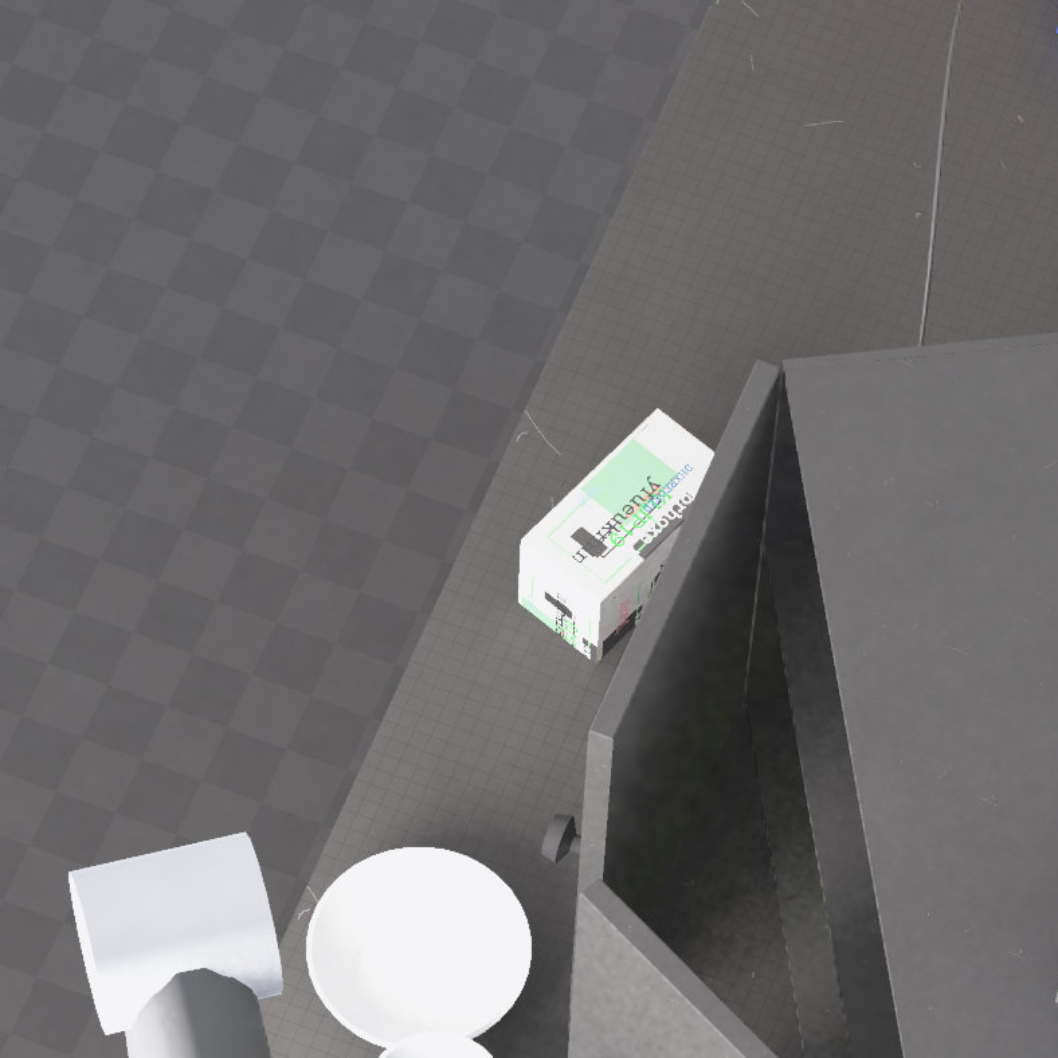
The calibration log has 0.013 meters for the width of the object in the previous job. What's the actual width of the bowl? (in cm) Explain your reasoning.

Distance ≈ 355.4 cm
Opposite edges: (306, 957), (529, 933)
Apparent size = √((529 − 306)² + (957 − 933)²) = 224 px
Focal length ≈ 6170 px
True size = distance × apparent size ÷ focal length = 355.4 × 224 ÷ 6170 = 12.9 cm
